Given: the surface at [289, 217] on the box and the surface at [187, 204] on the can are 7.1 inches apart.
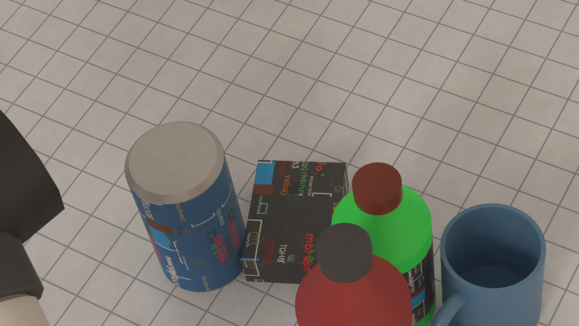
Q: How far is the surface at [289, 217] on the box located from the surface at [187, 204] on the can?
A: 7.1 inches
